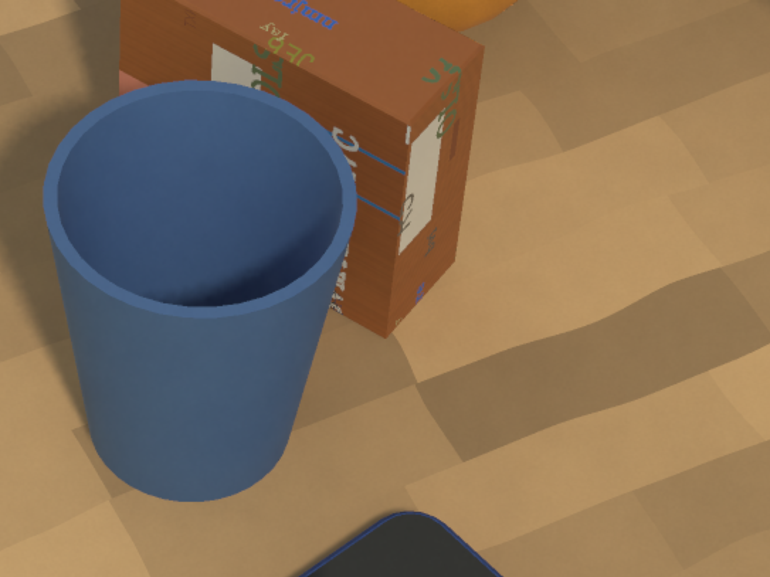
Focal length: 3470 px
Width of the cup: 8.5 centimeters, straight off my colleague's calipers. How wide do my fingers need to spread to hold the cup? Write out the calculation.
Real size ~ 8.5 cm (from the question)
Answer: 8.5 cm
